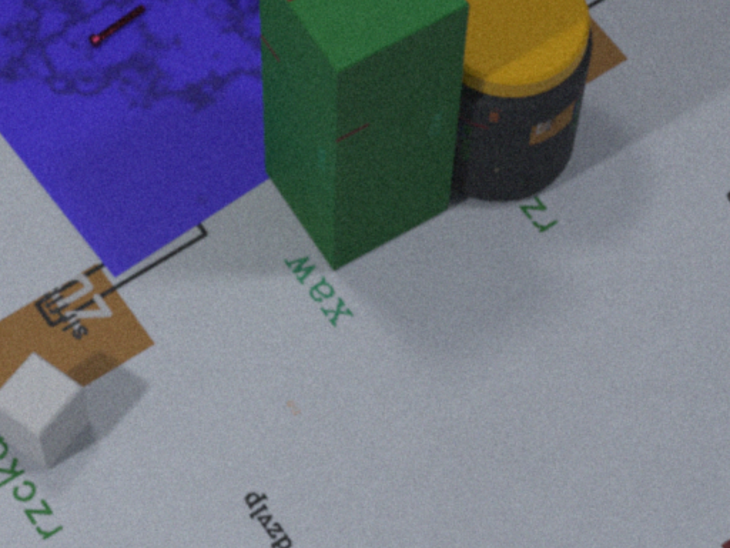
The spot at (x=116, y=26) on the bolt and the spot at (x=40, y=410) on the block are 0.245 meters apart.
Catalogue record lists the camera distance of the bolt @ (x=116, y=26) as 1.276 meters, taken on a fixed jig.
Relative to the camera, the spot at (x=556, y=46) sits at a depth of 1.145 meters.
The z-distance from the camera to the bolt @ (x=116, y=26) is 1.276 meters.
